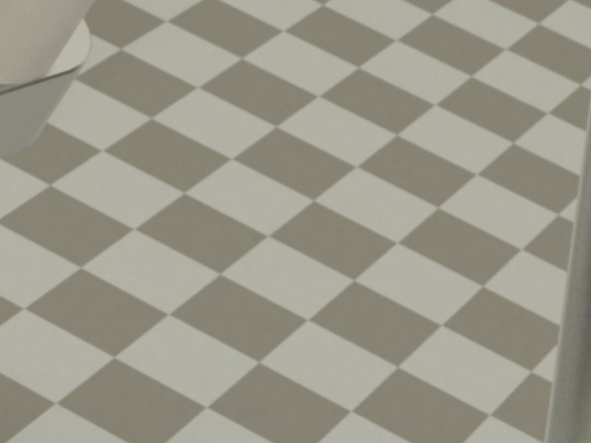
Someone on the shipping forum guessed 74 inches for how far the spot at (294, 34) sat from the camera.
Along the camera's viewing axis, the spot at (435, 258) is 53.3 inches out.
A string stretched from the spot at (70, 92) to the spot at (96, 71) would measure 1.2 inches.
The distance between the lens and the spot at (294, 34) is 59.8 inches.
